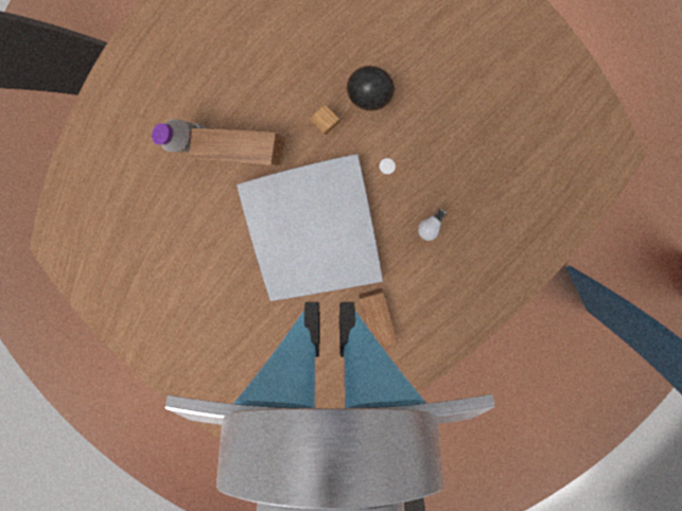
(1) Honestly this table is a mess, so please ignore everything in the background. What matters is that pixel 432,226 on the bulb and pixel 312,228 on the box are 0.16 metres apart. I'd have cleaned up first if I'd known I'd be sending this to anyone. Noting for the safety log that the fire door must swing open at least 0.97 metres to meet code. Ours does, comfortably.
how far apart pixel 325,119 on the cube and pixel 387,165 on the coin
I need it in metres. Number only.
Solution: 0.104
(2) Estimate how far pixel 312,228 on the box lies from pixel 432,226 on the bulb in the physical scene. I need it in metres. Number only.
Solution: 0.16
